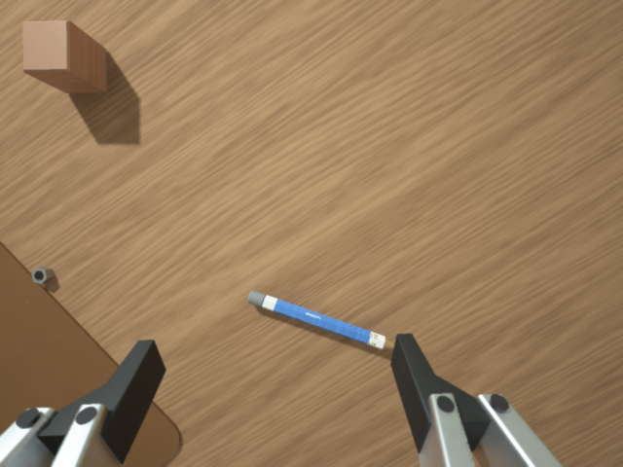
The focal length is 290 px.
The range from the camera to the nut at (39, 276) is 9.9 inches.
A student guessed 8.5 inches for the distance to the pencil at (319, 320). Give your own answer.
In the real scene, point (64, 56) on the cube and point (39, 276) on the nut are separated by 7.2 inches, point to point.
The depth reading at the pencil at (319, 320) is 8.9 inches.
